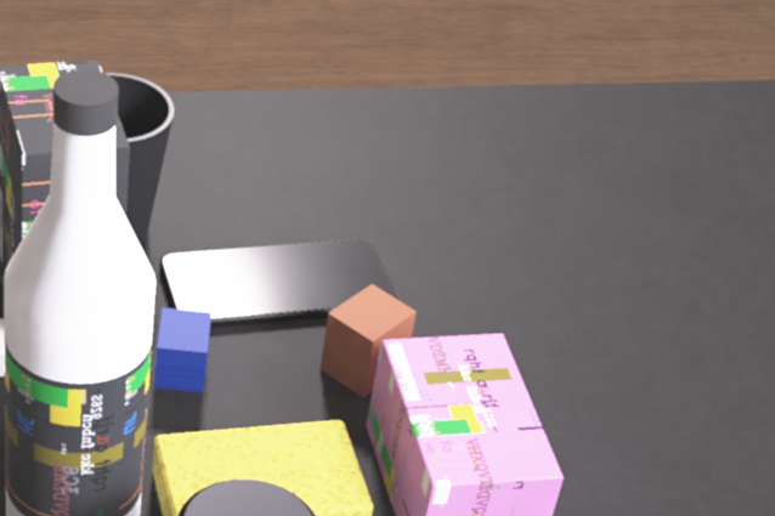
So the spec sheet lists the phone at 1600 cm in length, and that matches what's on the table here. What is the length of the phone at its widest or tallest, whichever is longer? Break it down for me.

1600 cm can't be right, so I'll go by the picture.
Distance ≈ 119.6 cm
Edges: (168, 292), (385, 275)
Size in the image = √((385 − 168)² + (292 − 275)²) = 218 px
Focal length ≈ 1780 px
Physical size = distance × size in the image / focal length = 119.6 × 218 / 1780 = 14.6 cm
